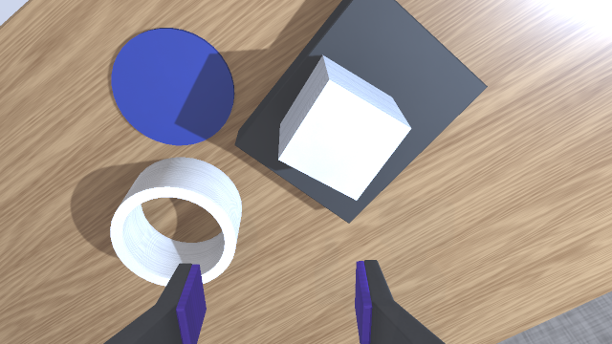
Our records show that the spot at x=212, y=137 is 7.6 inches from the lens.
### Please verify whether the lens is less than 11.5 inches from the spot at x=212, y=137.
yes

